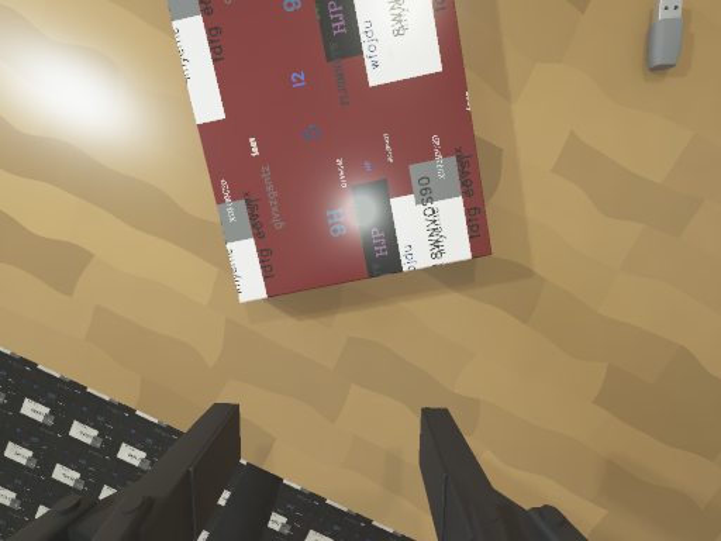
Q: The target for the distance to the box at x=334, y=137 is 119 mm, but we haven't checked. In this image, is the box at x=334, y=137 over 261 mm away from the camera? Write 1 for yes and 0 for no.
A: 0
